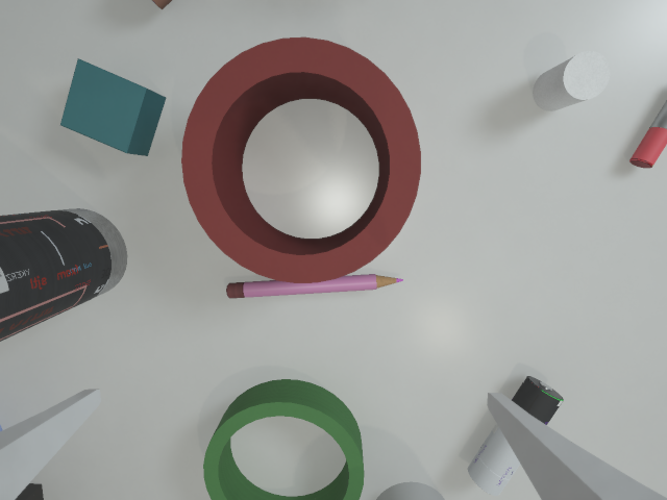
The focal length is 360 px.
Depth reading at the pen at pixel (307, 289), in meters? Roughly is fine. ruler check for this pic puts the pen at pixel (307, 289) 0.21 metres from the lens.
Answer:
0.21 metres
